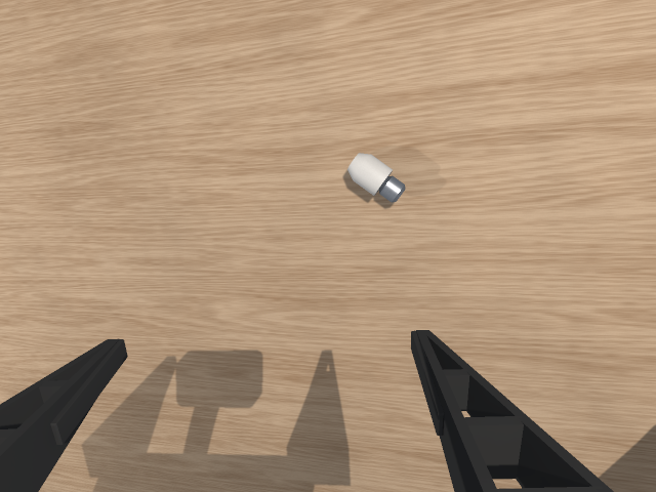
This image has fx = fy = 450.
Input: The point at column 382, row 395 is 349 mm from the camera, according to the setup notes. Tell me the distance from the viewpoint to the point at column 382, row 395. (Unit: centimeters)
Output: Depth: 34.9cm.
